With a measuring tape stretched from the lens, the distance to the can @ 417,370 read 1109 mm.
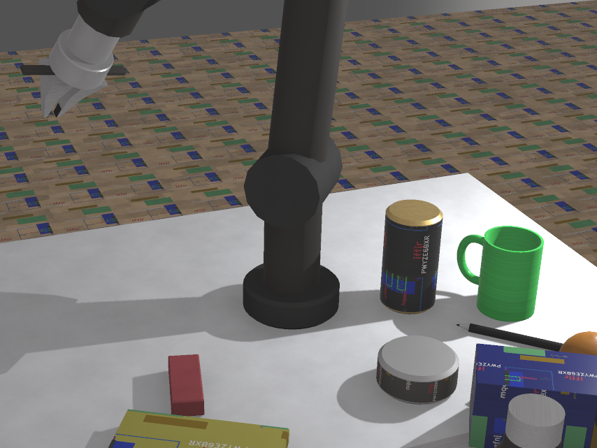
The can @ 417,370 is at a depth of 1109 mm.
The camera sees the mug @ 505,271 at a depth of 1240 mm.
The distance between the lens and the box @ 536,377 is 1029 mm.
